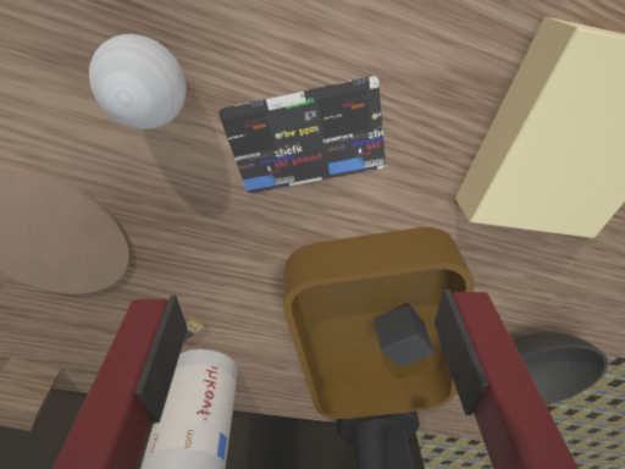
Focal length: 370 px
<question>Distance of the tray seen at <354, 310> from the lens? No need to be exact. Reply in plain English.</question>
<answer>The depth of the tray seen at <354, 310> is 30 cm.</answer>
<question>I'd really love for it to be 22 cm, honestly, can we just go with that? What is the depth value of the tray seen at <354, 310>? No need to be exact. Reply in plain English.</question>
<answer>The camera sees the tray seen at <354, 310> at a depth of 30 cm.</answer>
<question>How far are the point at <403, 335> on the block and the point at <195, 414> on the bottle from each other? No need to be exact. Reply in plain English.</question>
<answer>From the point at <403, 335> on the block to the point at <195, 414> on the bottle it is 17 cm.</answer>
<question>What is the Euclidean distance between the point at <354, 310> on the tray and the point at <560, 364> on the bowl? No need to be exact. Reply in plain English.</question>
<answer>The Euclidean distance from the point at <354, 310> on the tray to the point at <560, 364> on the bowl measures 22 cm.</answer>
